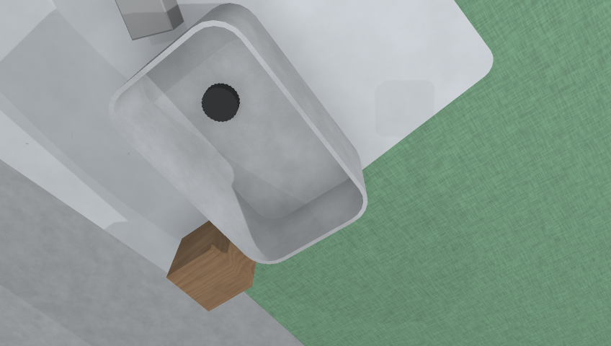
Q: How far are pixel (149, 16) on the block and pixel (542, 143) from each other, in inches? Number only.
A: 14.9
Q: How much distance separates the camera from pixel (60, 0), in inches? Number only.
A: 14.4
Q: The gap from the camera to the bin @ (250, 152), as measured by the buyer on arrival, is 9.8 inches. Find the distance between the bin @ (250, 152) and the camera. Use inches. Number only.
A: 9.8
